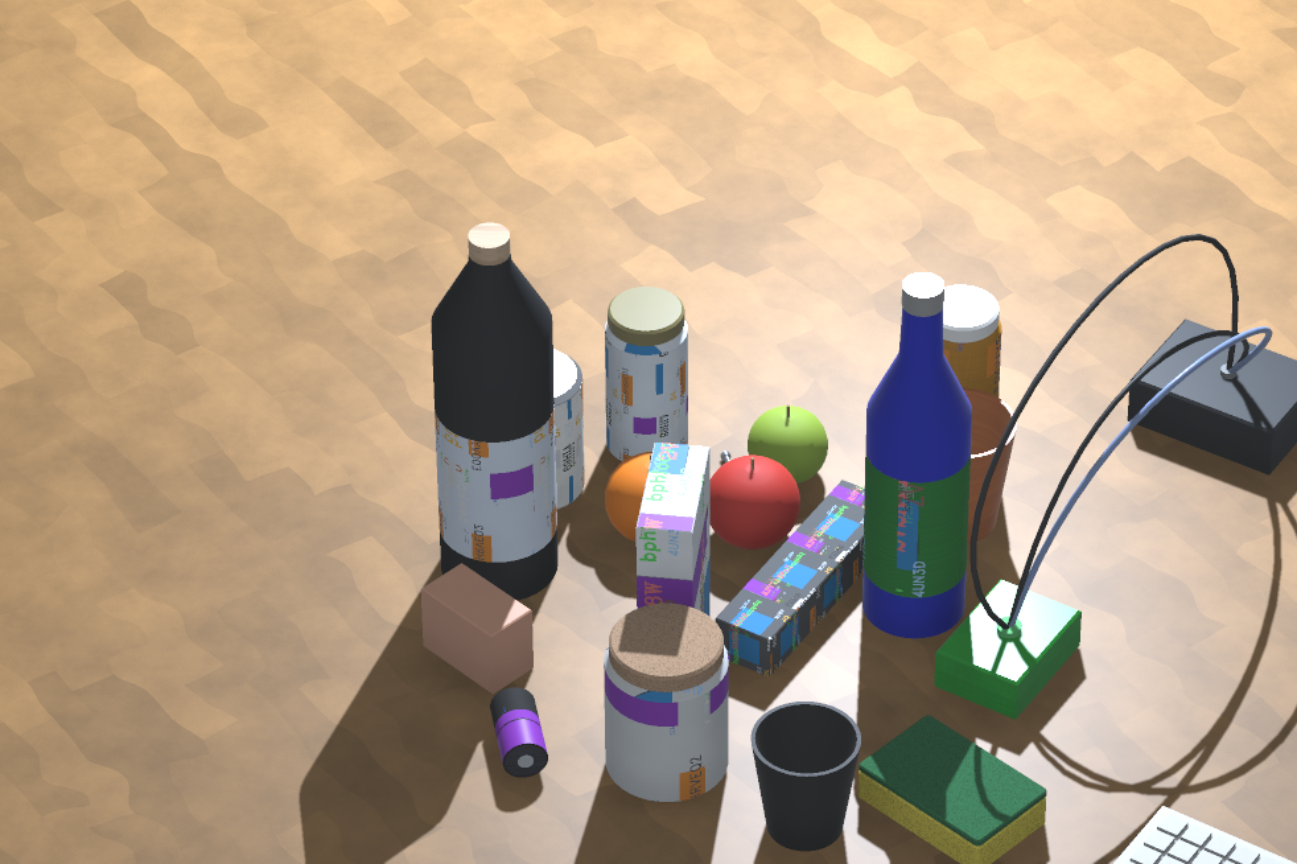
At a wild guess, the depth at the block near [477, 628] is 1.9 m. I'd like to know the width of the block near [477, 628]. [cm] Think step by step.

Distance from the camera ≈ 400.4 cm
Edge pixels: (452, 664), (502, 591)
Span in pixels = sqrt((502 - 452)^2 + (664 - 591)^2) = 88 px
Focal length ≈ 5490 px
Real span = distance from the camera * span in pixels / focal length = 400.4 * 88 / 5490 = 6.4 cm
